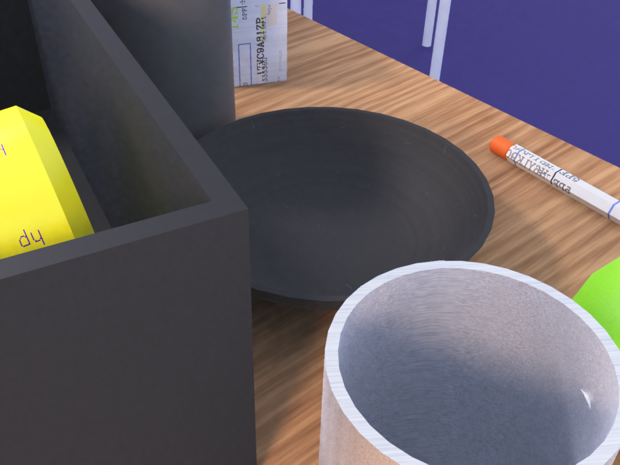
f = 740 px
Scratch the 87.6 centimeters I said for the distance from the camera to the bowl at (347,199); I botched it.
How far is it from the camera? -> approximately 39.3 centimeters
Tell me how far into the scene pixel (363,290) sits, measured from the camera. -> approximately 18.7 centimeters
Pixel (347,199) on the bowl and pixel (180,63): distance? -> approximately 11 centimeters
